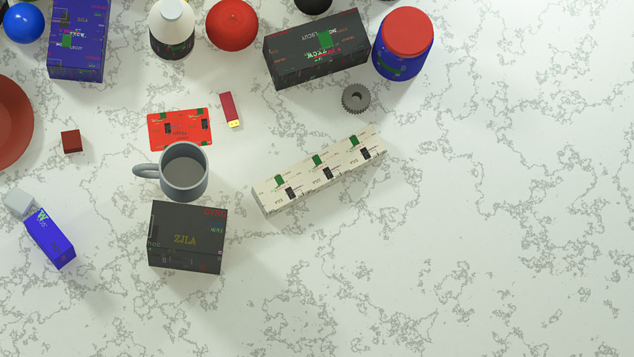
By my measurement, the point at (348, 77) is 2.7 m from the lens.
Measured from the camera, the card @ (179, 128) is 2.7 m away.
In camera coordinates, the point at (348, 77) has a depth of 2.7 m.
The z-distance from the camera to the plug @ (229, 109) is 2.7 m.
